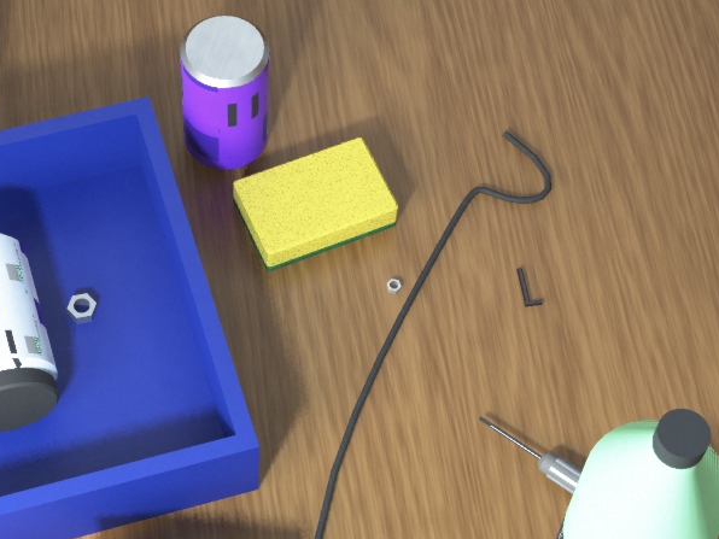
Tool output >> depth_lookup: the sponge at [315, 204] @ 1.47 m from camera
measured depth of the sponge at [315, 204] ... 1.47 m
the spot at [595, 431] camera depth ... 1.42 m
